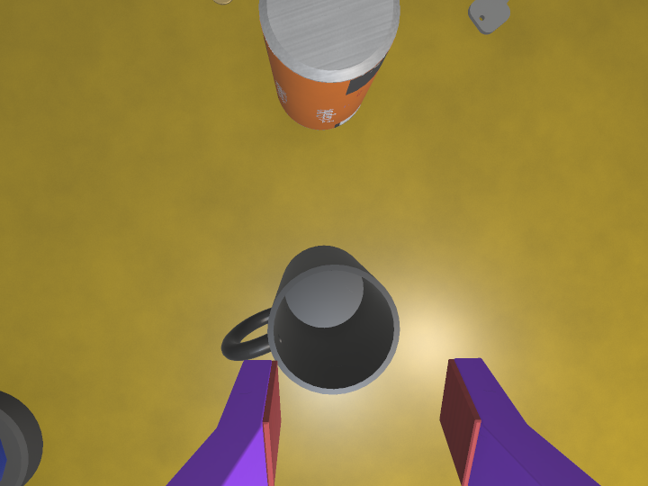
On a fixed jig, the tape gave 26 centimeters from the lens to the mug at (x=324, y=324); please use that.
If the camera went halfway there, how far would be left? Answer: 13 centimeters.
